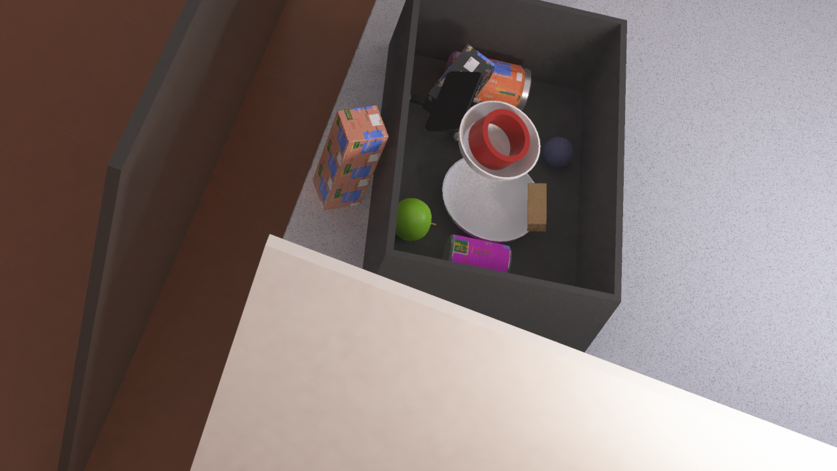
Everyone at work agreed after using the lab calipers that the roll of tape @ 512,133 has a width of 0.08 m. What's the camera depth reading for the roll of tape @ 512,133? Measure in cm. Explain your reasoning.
Physical size = 8.0 cm (your figure)
Endpoints: (473, 154), (524, 124)
Apparent size = sqrt((524 - 473)**2 + (154 - 124)**2) = 59 px
Focal length ~ 1690 px
Distance = focal length * physical size / apparent size = 1690 * 8.0 / 59 = 229.2 cm
